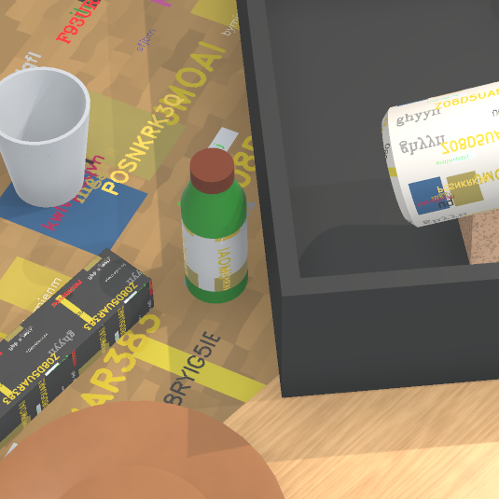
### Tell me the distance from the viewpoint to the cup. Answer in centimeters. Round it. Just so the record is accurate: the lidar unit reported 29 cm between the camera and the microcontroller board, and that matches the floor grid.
I'd estimate 144 cm.

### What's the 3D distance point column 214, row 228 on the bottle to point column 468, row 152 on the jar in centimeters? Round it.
~18 cm

